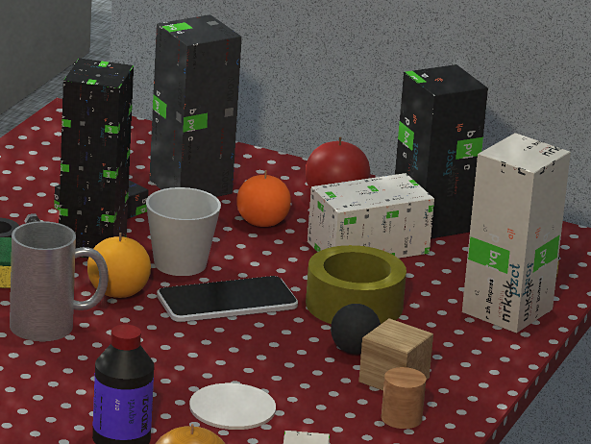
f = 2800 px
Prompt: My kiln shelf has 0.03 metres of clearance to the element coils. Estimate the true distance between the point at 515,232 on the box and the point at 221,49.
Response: 0.45 metres

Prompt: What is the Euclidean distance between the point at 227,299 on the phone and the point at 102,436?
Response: 0.34 metres

